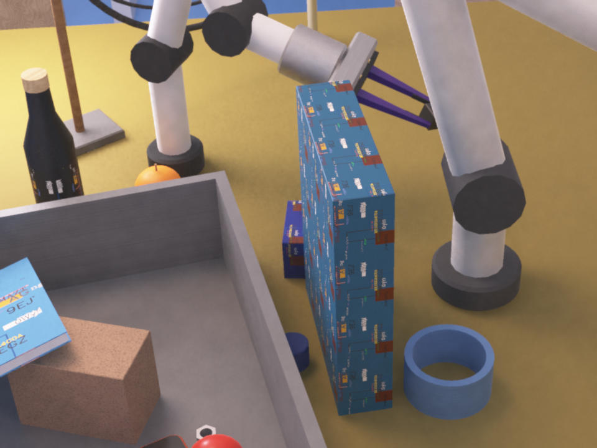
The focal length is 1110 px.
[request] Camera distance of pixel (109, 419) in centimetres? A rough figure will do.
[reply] 110 cm.
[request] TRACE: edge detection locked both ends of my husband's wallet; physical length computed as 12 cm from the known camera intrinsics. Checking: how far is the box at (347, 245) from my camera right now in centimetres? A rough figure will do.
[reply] 101 cm.
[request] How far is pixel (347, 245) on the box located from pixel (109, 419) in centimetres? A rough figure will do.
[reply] 31 cm.
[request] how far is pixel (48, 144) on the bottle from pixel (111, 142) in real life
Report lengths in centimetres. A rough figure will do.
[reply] 28 cm.
